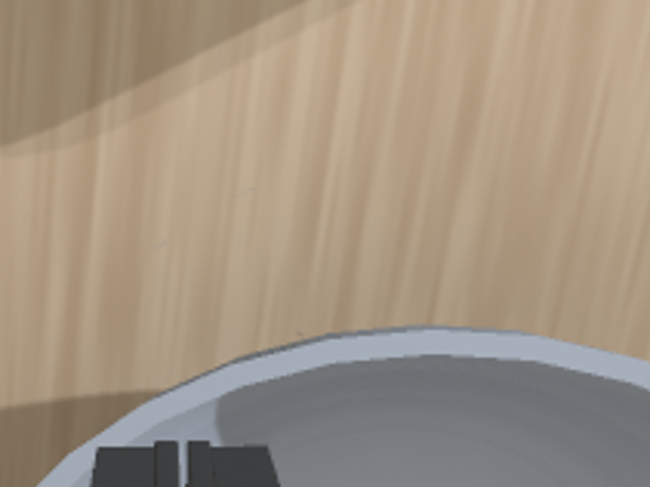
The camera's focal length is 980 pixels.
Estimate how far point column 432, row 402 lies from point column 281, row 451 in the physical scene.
25 mm.

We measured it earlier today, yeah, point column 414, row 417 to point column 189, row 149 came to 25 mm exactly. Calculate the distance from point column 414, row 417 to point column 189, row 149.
25 mm.

